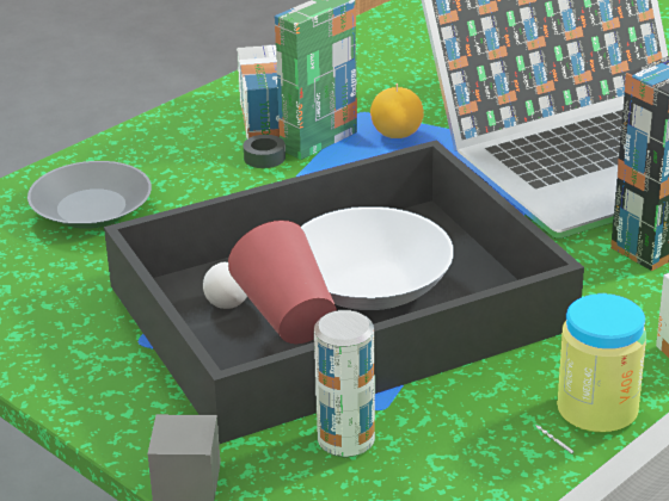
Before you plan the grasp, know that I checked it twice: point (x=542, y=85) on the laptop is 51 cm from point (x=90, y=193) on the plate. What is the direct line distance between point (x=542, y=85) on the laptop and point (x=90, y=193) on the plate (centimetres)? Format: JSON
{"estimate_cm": 51}

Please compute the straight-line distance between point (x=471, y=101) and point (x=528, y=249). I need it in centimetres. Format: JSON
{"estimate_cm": 29}

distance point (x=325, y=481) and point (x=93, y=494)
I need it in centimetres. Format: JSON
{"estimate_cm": 94}

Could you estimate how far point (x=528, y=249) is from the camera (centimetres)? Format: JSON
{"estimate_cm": 151}

